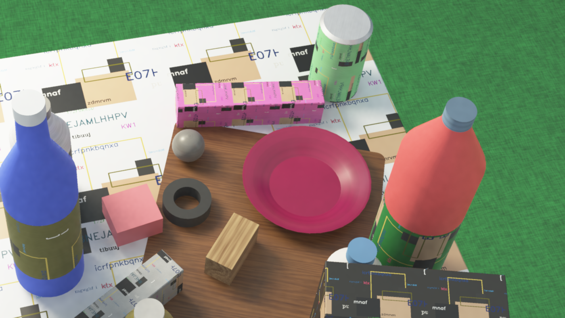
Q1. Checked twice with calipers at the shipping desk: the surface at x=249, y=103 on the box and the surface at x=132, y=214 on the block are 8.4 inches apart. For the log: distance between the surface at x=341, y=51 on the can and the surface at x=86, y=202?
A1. 14.3 inches

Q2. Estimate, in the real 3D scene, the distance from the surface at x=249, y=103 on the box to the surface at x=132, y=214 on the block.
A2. 8.4 inches

